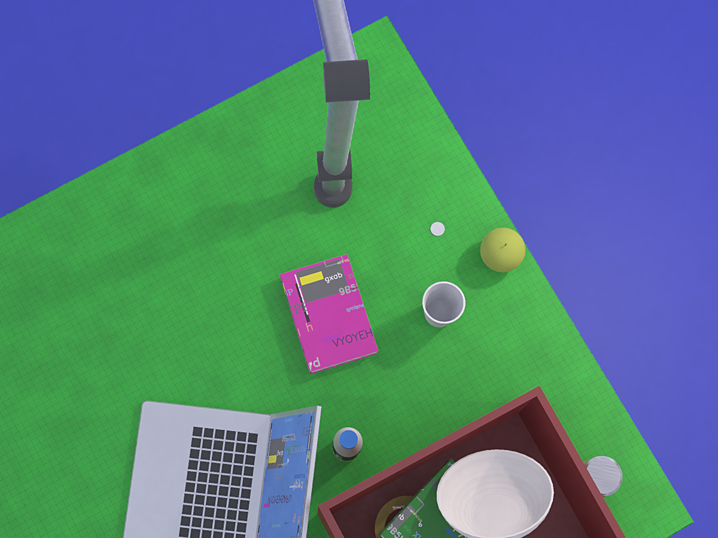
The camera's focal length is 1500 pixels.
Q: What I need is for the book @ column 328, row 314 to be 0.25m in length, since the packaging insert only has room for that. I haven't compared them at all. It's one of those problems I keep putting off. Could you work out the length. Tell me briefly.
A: 0.18m, roughly.
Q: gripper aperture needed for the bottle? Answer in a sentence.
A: It measures about 0.05m.
